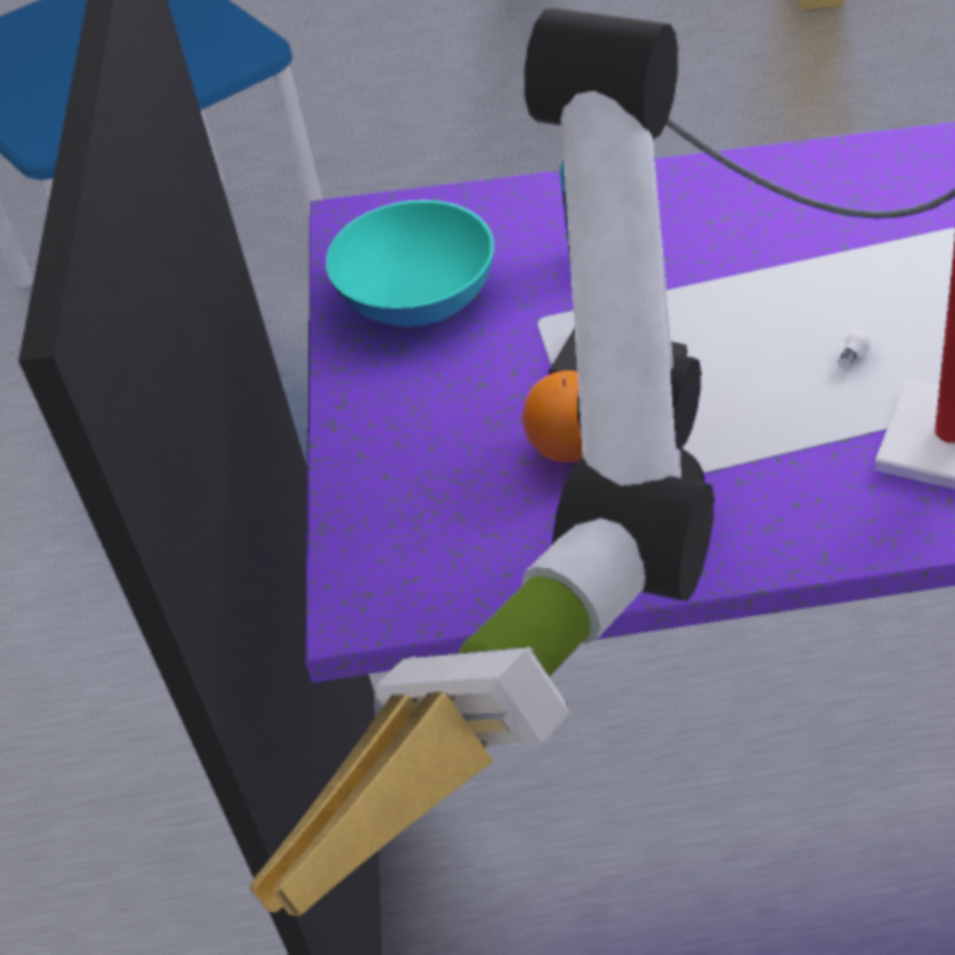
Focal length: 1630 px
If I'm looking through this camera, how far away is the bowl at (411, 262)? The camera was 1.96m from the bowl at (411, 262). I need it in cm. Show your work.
Depth = 196.0 cm (your figure)
Answer: 196.0 cm
